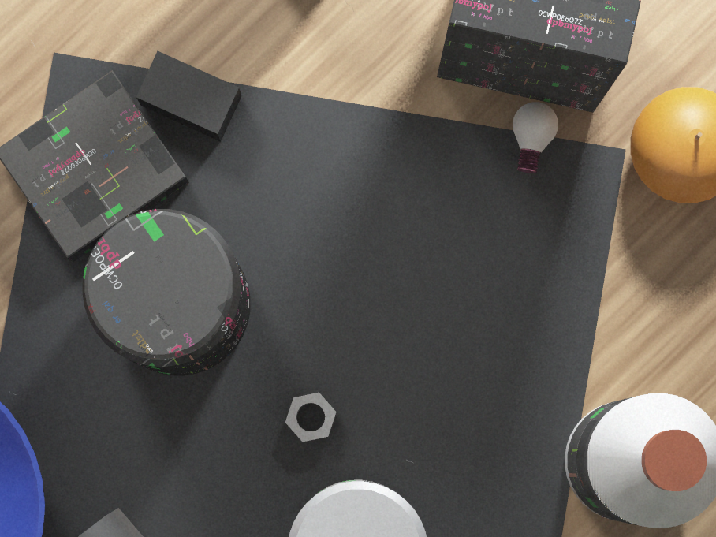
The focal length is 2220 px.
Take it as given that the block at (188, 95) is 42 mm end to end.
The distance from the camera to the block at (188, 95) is 975 mm.
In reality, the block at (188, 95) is 25 mm wide.
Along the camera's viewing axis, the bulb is 979 mm out.
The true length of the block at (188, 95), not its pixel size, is 42 mm.
